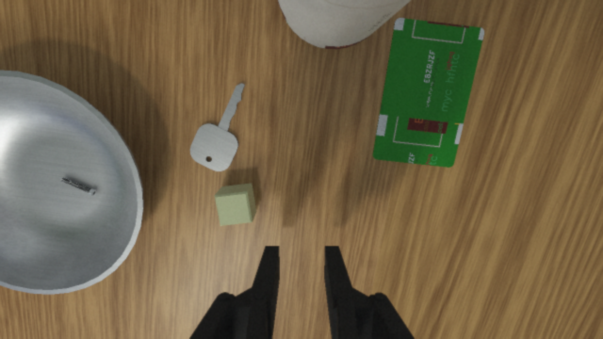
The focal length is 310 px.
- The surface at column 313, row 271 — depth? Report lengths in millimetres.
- 224mm
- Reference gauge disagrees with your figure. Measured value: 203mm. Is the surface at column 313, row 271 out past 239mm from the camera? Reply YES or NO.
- NO
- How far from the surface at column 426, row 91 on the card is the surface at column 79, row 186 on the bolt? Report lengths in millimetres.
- 208mm
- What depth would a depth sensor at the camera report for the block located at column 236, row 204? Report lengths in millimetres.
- 173mm
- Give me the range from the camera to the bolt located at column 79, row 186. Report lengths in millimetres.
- 182mm
